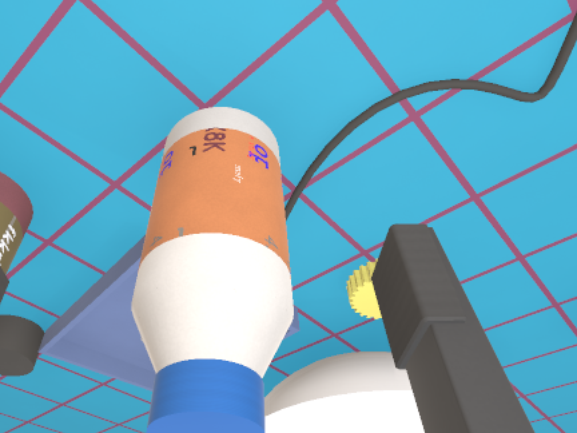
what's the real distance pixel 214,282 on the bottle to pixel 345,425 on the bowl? Approx. 31.7 cm
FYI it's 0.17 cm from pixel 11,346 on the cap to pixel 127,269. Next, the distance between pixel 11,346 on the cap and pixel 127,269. That 0.17 cm doesn't fit this picture. I'd estimate 10.8 cm.
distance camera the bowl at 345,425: Approx. 38.5 cm
